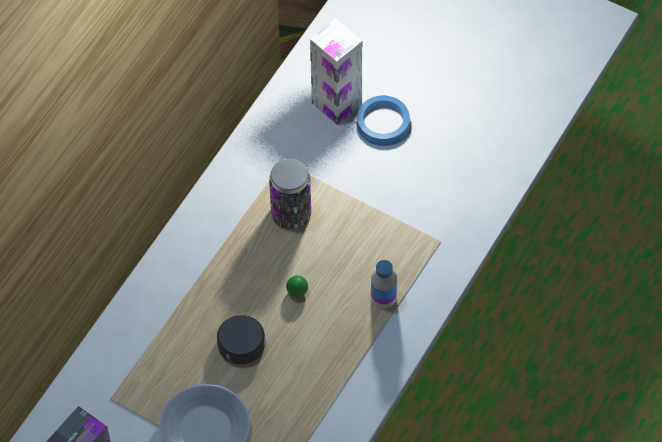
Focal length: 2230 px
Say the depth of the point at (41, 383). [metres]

4.76 m

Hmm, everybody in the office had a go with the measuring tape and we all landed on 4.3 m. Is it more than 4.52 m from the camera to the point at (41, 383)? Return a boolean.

false

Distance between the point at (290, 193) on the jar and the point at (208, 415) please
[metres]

0.38 m

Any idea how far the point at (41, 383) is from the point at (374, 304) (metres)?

0.94 m

